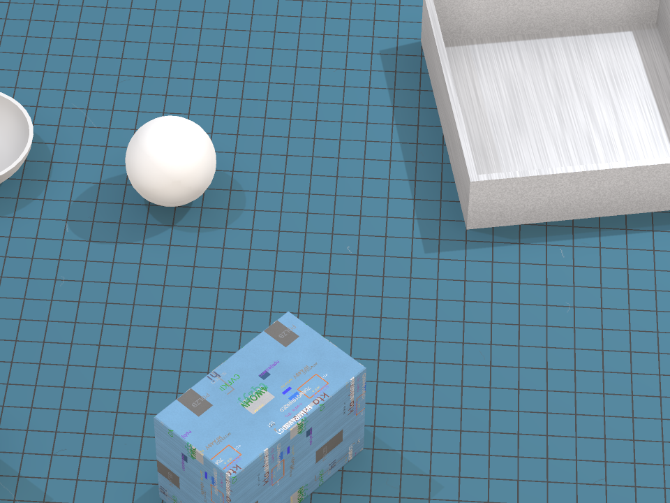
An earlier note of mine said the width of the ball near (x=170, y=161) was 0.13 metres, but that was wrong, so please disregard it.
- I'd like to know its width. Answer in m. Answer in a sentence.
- My estimate is 0.07 metres.
